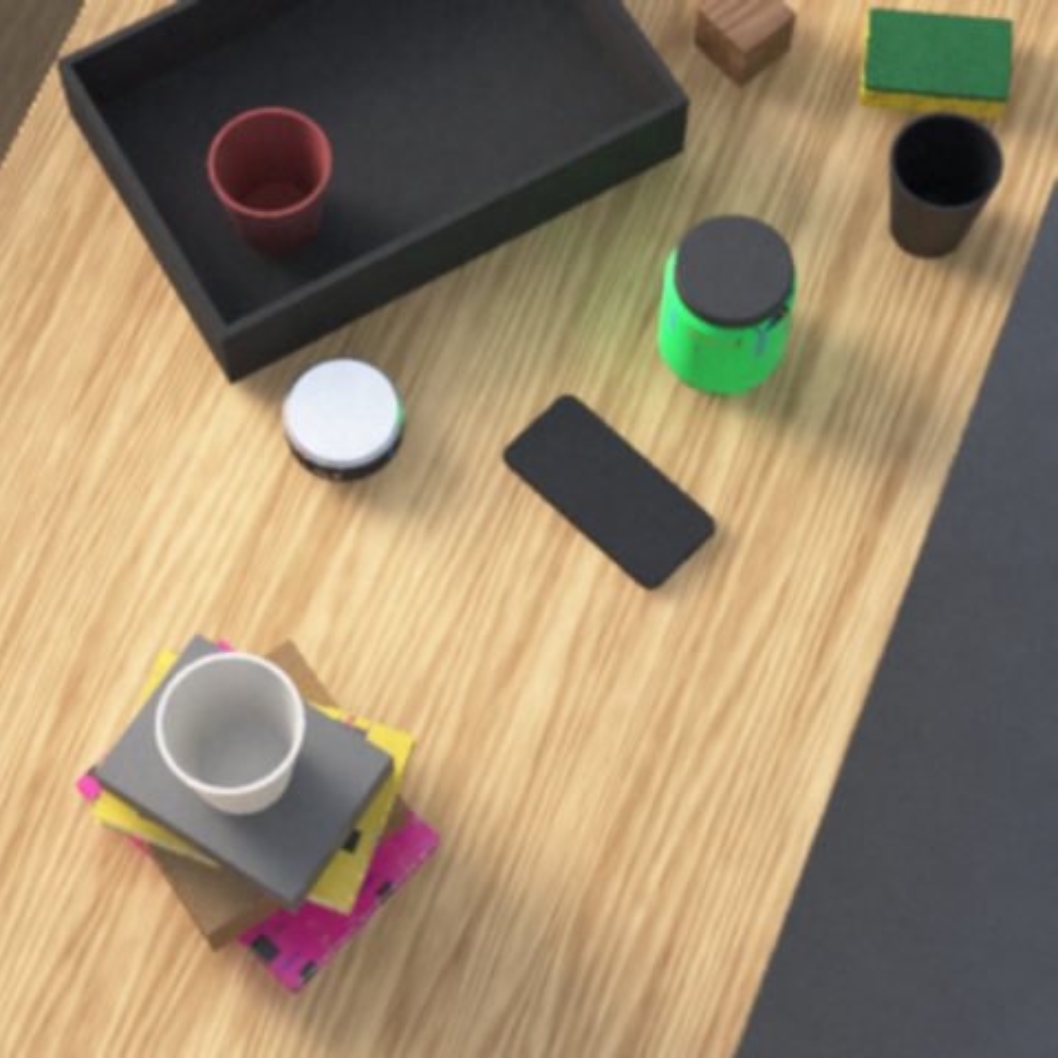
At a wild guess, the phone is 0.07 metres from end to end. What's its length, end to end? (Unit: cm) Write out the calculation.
Distance from the camera ~ 199.1 cm
Opposite edges: (532, 422), (686, 560)
Size in the image = sqrt((686 - 532)**2 + (560 - 422)**2) = 207 px
Focal length ~ 2840 px
True size = distance from the camera * size in the image / focal length = 199.1 * 207 / 2840 = 14.5 cm
